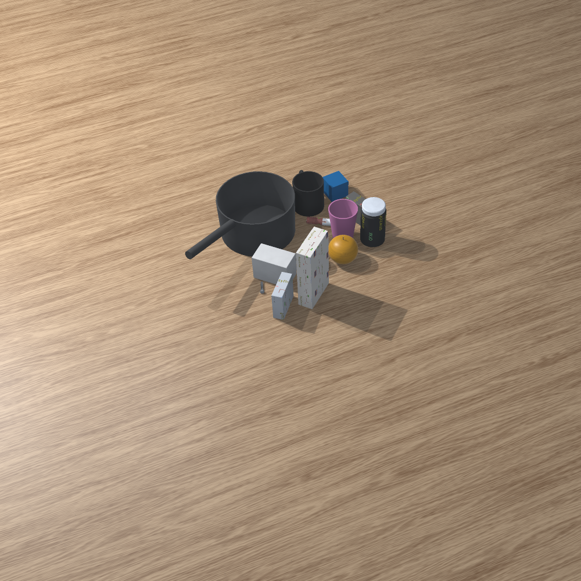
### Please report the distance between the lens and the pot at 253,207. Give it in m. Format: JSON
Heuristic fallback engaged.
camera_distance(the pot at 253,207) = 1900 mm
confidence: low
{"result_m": 2.37}

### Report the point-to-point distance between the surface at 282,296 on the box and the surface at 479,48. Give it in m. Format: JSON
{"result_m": 1.28}

